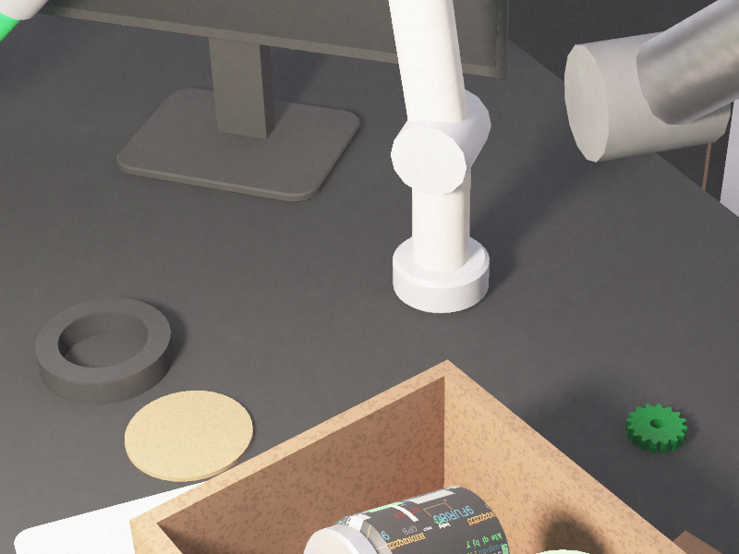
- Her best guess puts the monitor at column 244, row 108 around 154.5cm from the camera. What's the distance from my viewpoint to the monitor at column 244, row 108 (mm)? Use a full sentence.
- The range from the camera to the monitor at column 244, row 108 is 1514 millimetres.
